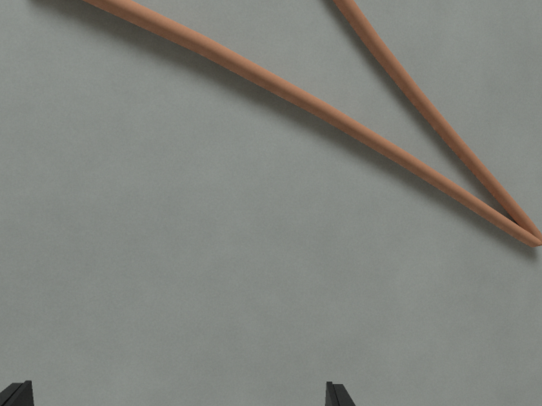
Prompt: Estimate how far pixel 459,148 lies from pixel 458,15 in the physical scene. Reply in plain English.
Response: The 3D distance between pixel 458,15 and pixel 459,148 comes to 6 cm.

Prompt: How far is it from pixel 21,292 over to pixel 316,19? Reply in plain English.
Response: Measured point to point, pixel 21,292 and pixel 316,19 are 13.8 cm apart.

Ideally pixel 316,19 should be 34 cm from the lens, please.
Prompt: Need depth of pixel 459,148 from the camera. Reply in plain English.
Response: The distance between the lens and pixel 459,148 is 19.2 cm.

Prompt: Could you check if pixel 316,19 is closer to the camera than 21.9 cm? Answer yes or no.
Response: Yes

